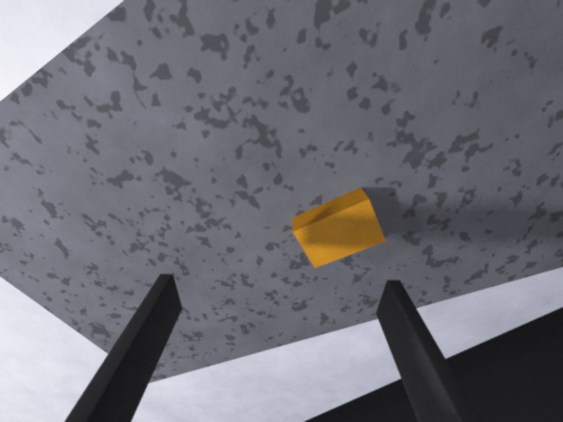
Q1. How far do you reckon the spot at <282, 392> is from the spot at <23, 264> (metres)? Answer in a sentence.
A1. The Euclidean distance from the spot at <282, 392> to the spot at <23, 264> measures 0.302 m.

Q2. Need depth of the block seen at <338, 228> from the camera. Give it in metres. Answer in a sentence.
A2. The camera sees the block seen at <338, 228> at a depth of 0.153 m.

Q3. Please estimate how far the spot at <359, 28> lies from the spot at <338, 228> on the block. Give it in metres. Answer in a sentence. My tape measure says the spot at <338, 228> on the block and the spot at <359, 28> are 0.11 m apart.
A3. Going straight from the spot at <338, 228> on the block to the spot at <359, 28> covers 0.11 m.

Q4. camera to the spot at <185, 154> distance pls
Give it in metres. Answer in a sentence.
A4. The camera depth at the spot at <185, 154> is 0.152 m.

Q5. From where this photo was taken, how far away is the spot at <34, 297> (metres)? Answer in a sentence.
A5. The range from the camera to the spot at <34, 297> is 0.221 m.

